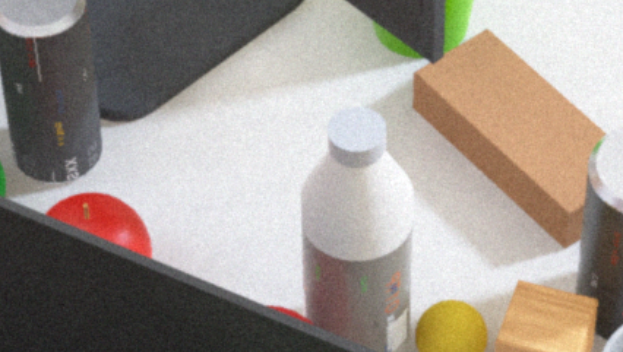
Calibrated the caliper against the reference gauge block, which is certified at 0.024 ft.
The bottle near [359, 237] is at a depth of 4.6 ft.
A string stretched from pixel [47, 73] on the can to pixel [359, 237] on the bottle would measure 0.7 ft.
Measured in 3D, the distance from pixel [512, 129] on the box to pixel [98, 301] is 1 ft.
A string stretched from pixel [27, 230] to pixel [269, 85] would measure 1 ft.
